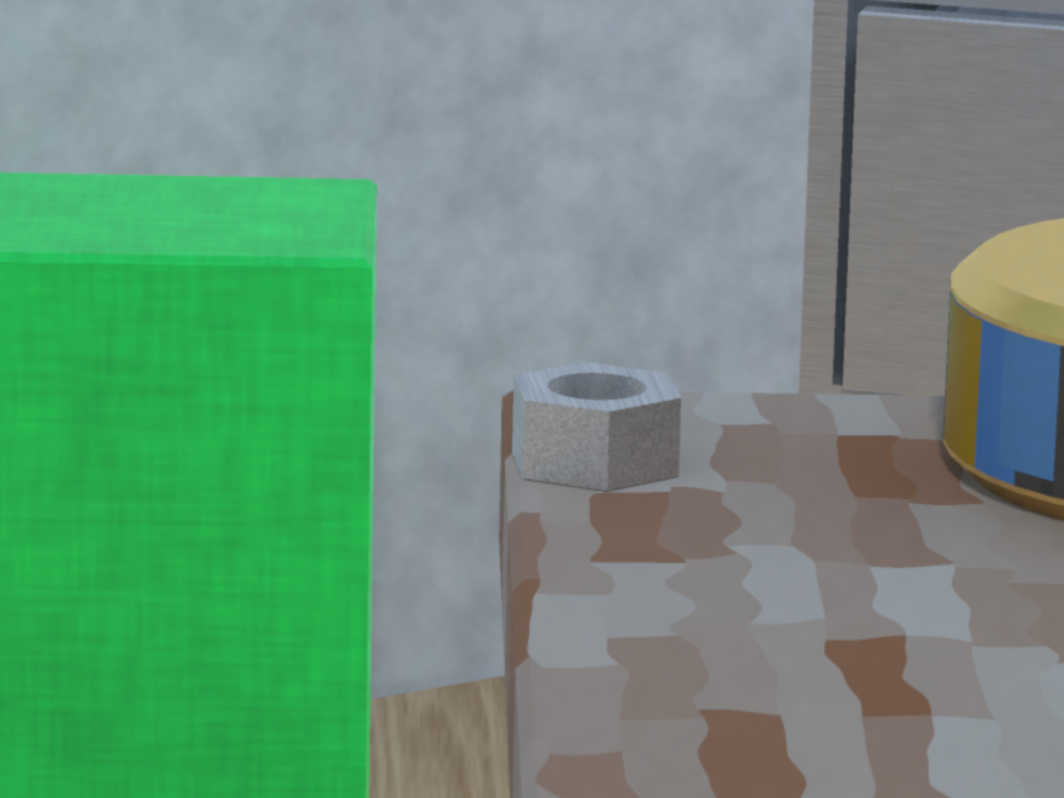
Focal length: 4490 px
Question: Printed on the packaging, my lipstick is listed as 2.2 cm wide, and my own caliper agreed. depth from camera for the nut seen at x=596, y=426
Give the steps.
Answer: Actual size ≈ 2.7 cm
Opposite edges: (512, 424), (679, 429)
Apparent size = √((679 - 512)² + (429 - 424)²) = 167 px
Depth = focal length × actual size / apparent size = 4490 × 2.7 / 167 = 72.6 cm
